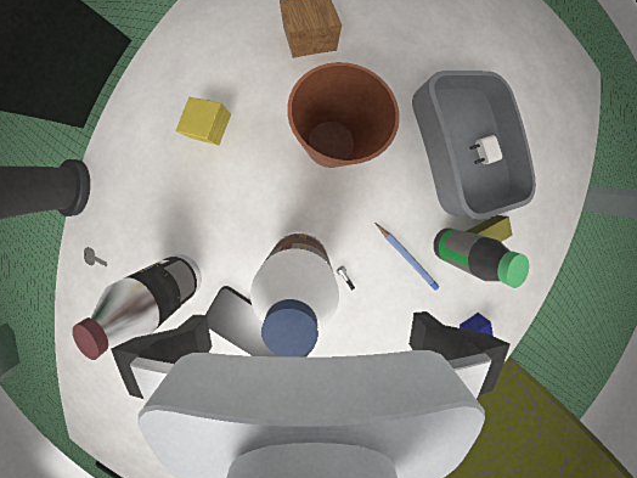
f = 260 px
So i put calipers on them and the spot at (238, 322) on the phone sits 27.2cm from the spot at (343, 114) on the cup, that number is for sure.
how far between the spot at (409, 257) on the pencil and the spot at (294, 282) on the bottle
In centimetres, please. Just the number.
18.8
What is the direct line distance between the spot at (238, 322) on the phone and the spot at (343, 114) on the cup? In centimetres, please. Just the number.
27.2
